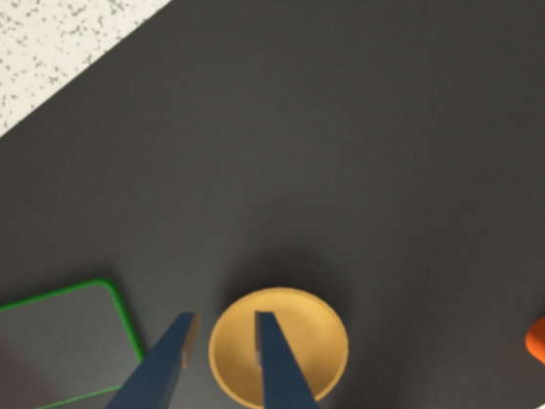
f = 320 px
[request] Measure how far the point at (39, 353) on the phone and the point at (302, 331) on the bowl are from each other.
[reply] About 0.167 m.
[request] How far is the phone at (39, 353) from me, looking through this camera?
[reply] About 0.194 m.
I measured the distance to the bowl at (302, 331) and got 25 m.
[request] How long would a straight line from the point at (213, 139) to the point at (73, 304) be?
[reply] About 0.132 m.
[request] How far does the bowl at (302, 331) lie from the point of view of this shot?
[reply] It looks closer to 0.208 m, so I'd double-check that 25 m.
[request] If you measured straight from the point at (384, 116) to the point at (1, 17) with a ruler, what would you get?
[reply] About 0.218 m.
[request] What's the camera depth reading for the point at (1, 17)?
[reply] About 0.164 m.
